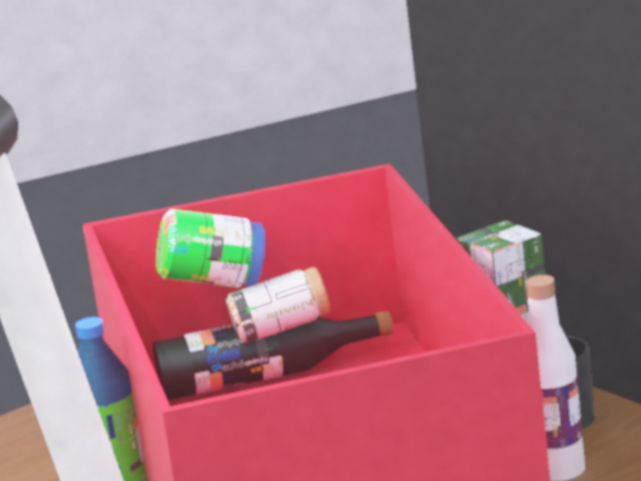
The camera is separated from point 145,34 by 5.99 m.
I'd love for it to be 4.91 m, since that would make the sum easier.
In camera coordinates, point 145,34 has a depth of 5.99 m.
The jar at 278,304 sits 2.82 m from the camera.
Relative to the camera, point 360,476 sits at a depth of 2.41 m.
